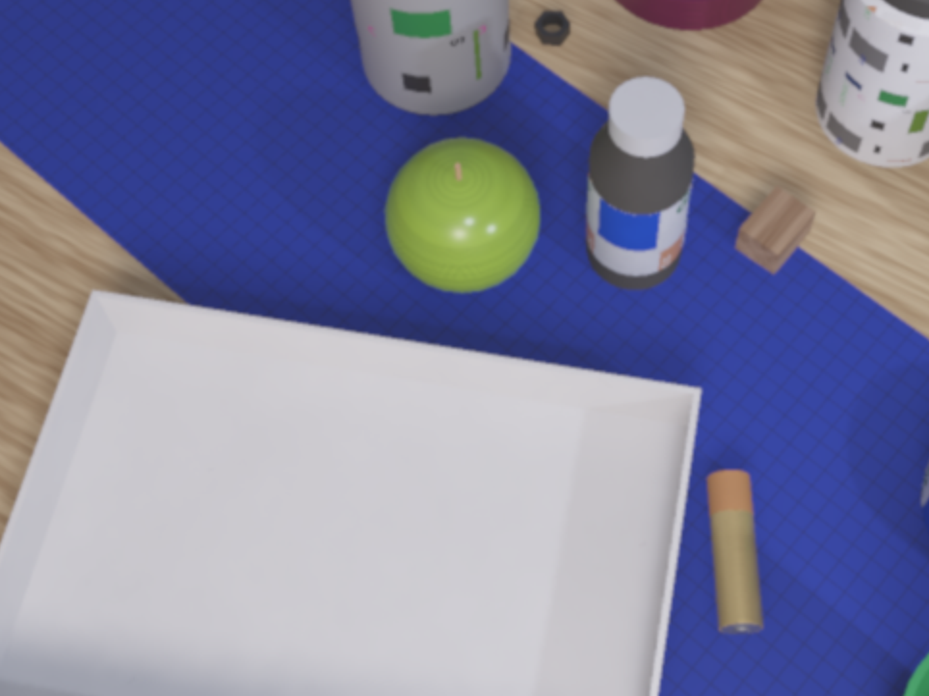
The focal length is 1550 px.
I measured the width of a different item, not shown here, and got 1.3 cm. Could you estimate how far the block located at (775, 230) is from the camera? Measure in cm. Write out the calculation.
Actual size ≈ 2.4 cm
Opposite edges: (755, 213), (795, 246)
Size in pixels = √((795 - 755)² + (246 - 213)²) = 52 px
Depth = focal length · actual size / size in pixels = 1550 · 2.4 / 52 = 71.5 cm
